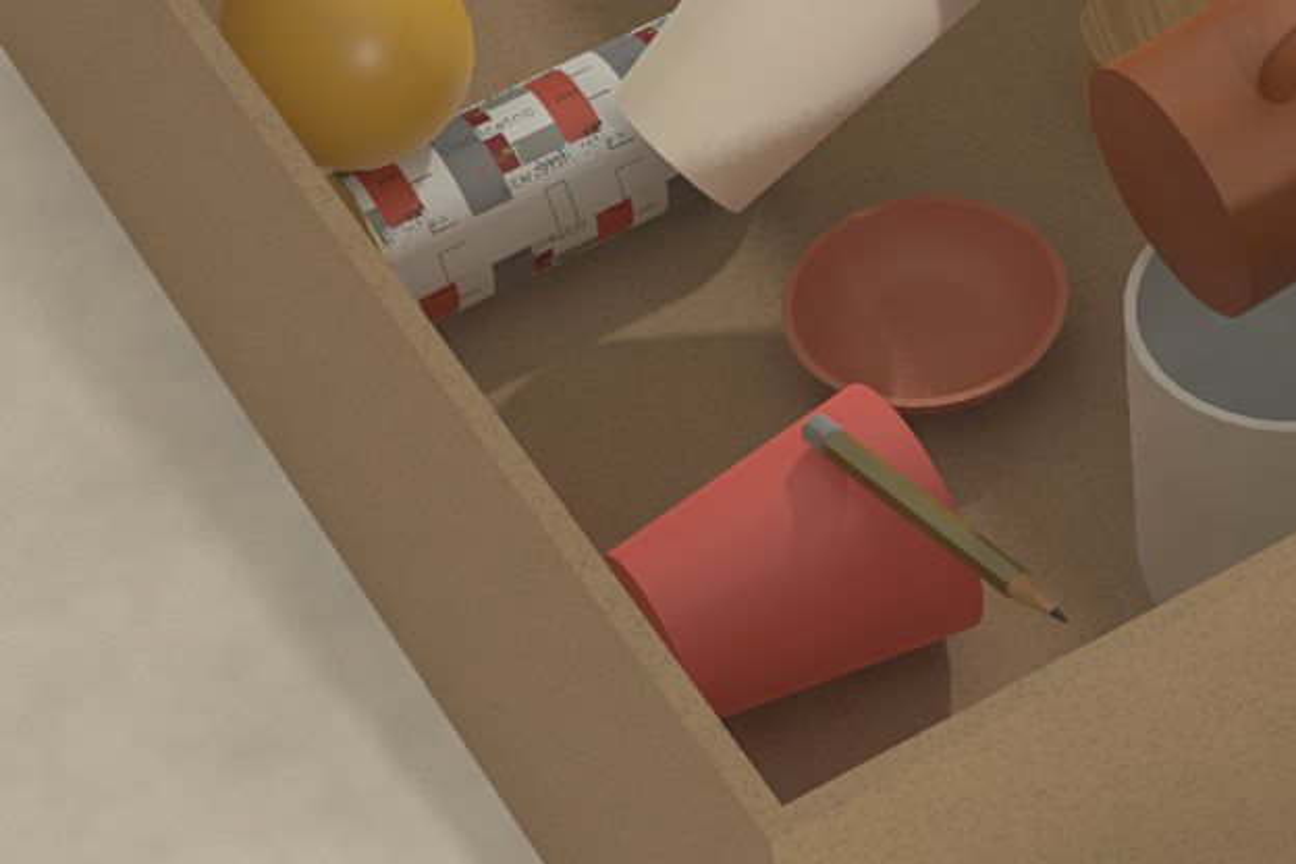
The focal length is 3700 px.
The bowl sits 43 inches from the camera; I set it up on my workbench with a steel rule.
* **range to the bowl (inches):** 43
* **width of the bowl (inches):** 3
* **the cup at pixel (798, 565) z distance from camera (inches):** 38
